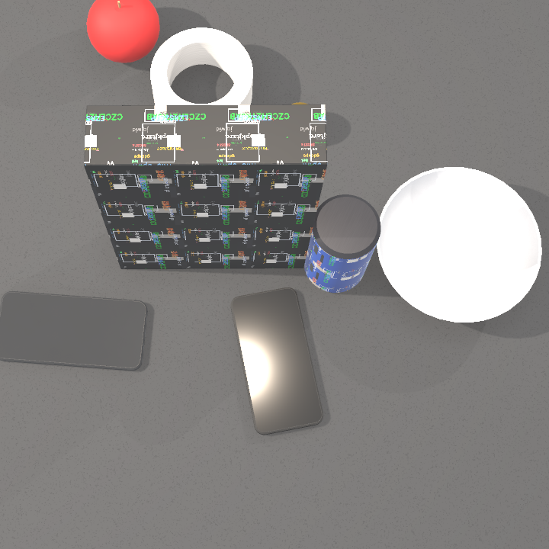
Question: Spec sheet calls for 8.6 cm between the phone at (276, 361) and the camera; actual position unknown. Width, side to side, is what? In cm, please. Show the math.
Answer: Depth ≈ 100.2 cm
Endpoints: (242, 367), (309, 354)
Size in the image = √((309 − 242)² + (367 − 354)²) = 68 px
Focal length ≈ 970 px
Actual size = depth × size in the image ÷ focal length = 100.2 × 68 ÷ 970 = 7.0 cm
